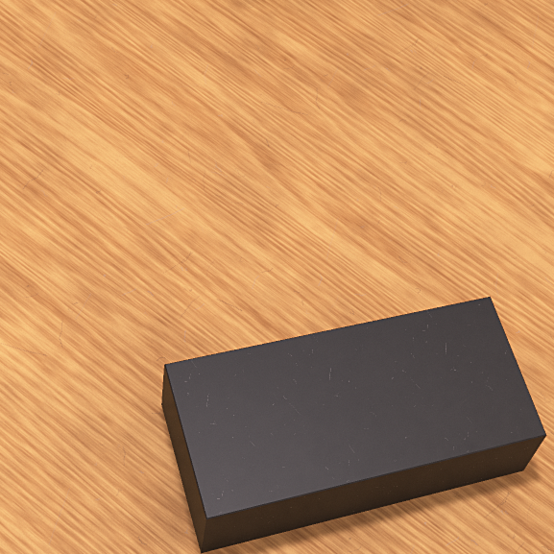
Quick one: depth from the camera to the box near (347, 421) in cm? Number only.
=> 91.7
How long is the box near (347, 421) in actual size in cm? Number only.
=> 24.9
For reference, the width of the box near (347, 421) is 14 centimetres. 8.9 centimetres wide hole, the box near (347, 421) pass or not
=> no
